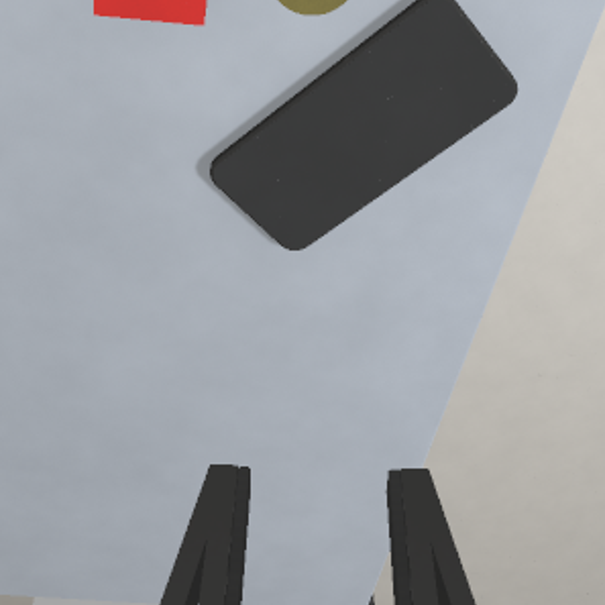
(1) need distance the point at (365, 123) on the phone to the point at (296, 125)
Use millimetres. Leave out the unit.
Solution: 36
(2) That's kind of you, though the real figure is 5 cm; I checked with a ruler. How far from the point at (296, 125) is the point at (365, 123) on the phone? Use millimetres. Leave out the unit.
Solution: 50
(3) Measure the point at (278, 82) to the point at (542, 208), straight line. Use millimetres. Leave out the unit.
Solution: 1489
